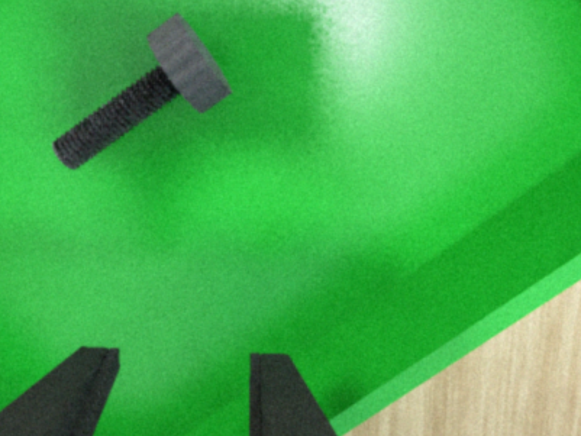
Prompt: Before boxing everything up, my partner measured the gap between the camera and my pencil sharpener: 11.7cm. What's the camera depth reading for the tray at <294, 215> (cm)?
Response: 12.7cm

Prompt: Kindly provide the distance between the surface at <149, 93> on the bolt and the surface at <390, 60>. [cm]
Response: 5.3cm

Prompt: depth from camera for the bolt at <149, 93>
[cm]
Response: 10.4cm

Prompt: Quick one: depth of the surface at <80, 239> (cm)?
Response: 12.5cm

